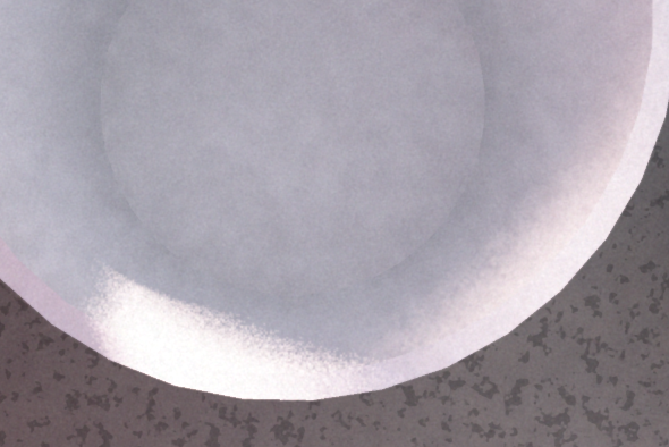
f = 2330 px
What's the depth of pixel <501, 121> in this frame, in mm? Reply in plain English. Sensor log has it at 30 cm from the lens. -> That's 300 mm.
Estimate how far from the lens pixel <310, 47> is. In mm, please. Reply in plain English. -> 311 mm from the camera.
